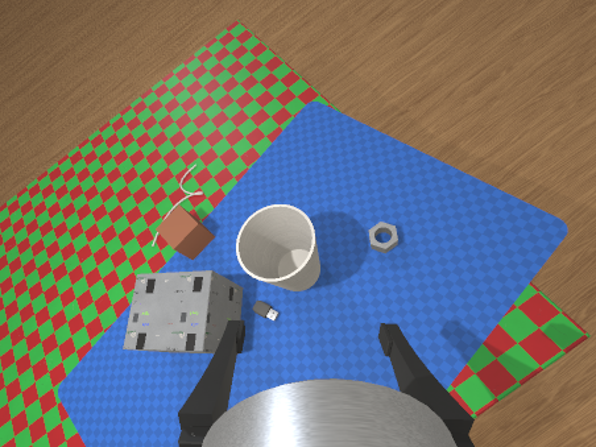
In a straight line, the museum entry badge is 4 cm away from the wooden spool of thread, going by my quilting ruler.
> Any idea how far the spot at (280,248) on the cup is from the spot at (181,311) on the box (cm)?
14.4
